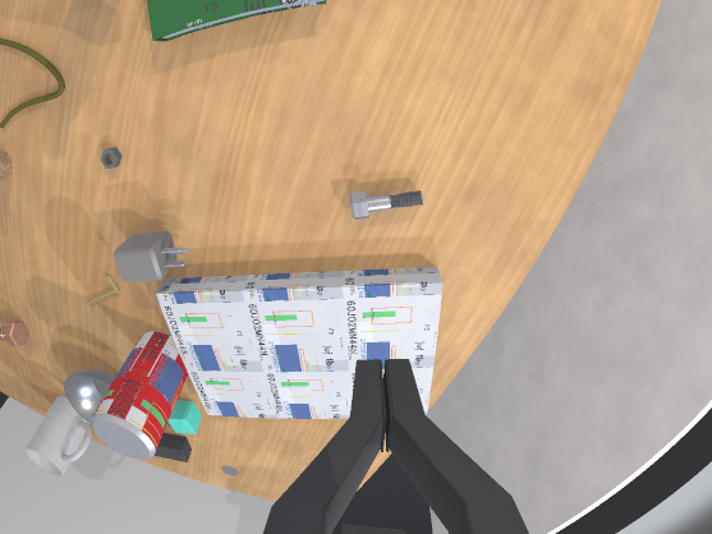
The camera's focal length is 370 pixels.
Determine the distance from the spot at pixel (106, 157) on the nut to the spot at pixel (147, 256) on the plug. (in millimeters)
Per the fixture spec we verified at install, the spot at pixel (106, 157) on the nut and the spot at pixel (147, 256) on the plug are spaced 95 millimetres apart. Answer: 95 millimetres
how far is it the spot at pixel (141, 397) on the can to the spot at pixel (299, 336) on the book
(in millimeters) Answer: 155 millimetres
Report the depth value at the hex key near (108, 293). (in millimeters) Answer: 317 millimetres
